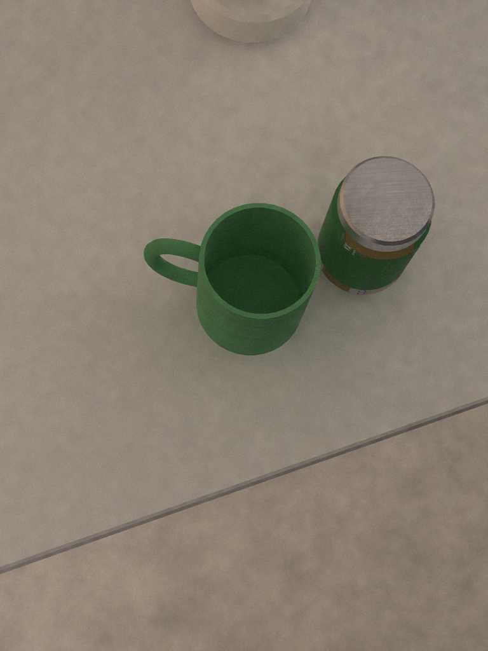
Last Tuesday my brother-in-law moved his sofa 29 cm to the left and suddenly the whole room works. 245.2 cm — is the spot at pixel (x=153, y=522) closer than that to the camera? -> yep
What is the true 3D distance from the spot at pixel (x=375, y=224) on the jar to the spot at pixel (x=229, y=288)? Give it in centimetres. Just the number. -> 12.8
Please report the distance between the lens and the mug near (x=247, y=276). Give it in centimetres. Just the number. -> 71.8
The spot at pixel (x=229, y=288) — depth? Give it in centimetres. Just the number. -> 71.5
